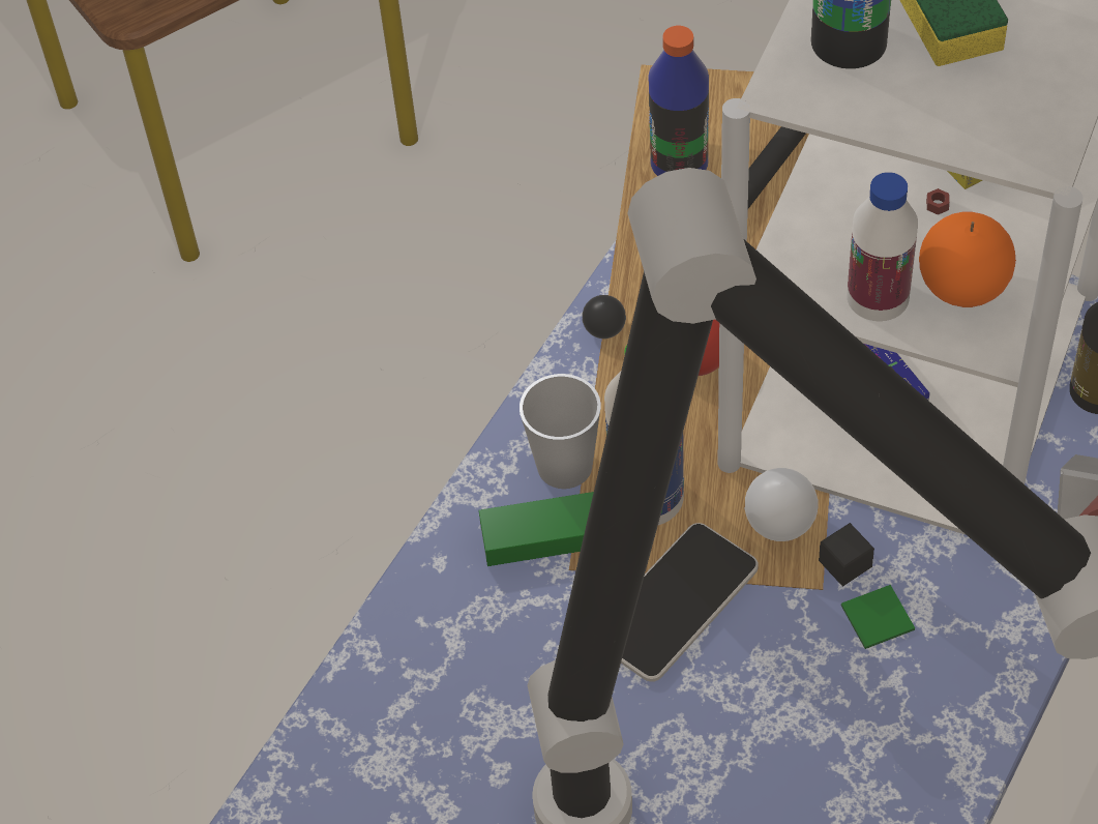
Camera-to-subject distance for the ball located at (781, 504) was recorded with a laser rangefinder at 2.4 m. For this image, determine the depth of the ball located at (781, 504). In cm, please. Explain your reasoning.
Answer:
Depth = 240.0 cm (your figure)
So the depth is 240.0 cm.
